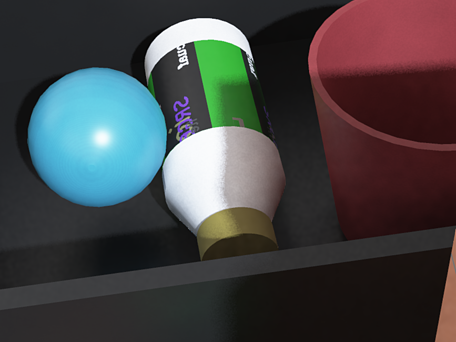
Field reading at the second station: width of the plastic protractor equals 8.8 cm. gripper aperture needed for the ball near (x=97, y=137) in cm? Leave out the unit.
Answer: 5.5
